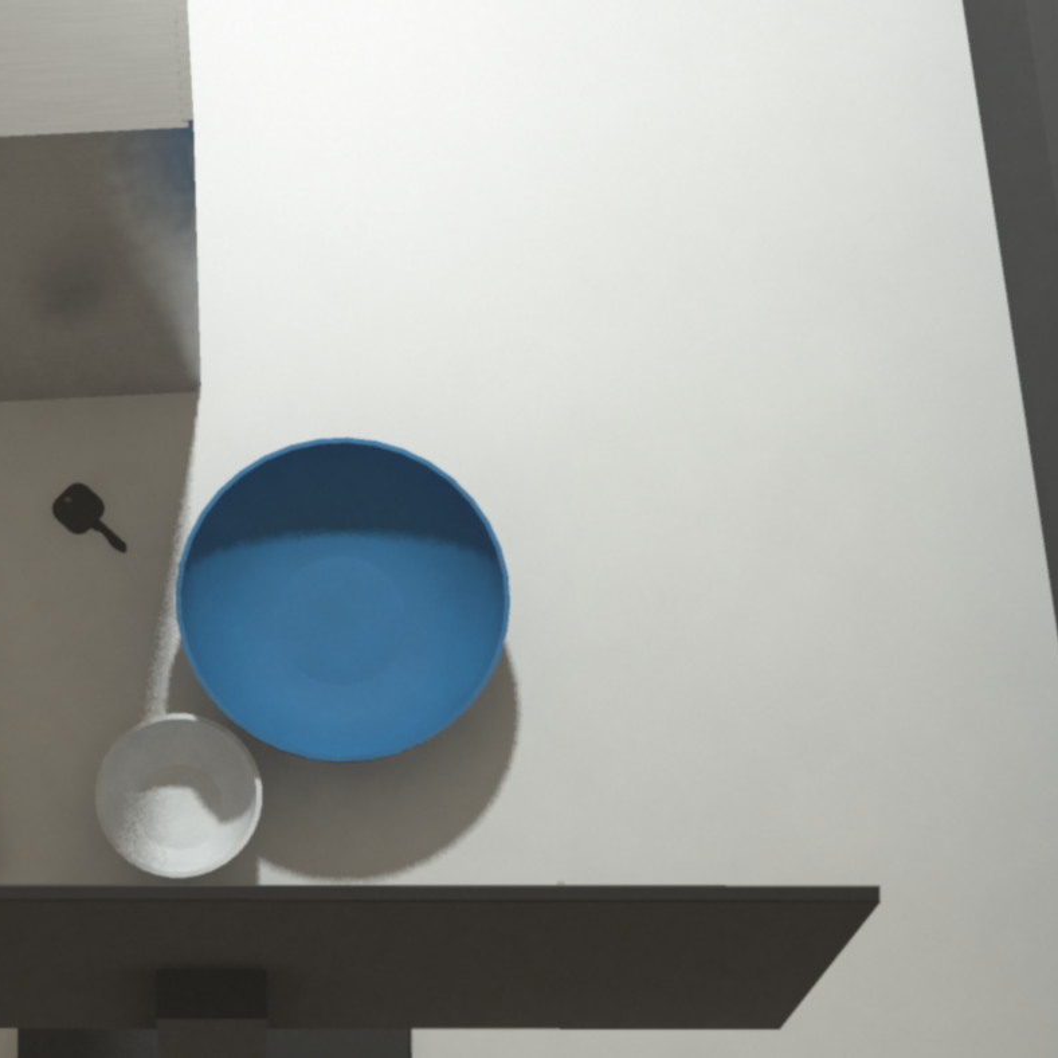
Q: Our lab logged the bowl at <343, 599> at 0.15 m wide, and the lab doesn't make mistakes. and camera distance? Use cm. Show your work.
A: True size ~ 15.0 cm (as stated)
Opposite edges: (176, 600), (509, 600)
Size in the image = 509 - 176 = 333 px
Focal length ~ 4300 px
Depth = focal length * true size / size in the image = 4300 * 15.0 / 333 = 193.7 cm
